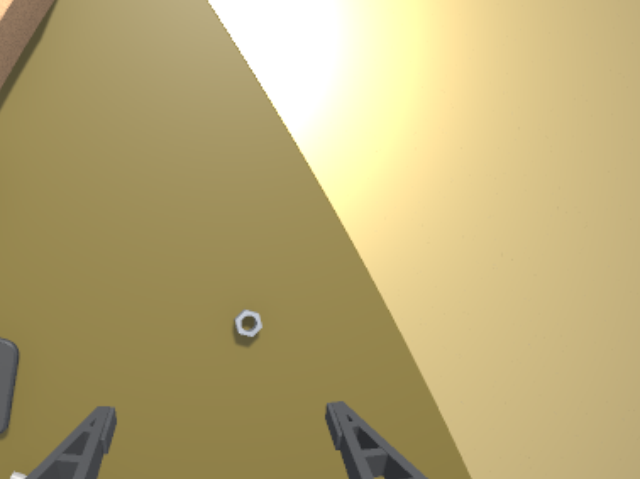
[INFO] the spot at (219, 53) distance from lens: 33cm
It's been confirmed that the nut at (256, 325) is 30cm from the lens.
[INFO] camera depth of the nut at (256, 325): 30cm
